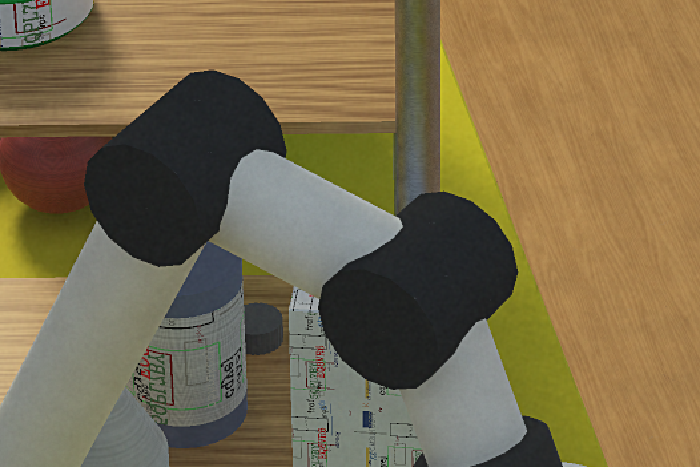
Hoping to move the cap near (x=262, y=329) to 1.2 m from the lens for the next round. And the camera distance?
2.07 m

